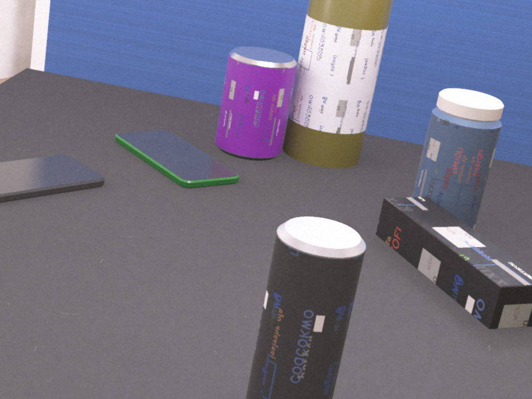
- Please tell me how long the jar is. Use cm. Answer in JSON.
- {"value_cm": 11.3}
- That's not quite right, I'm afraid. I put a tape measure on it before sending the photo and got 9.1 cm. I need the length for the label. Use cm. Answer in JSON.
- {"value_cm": 9.1}
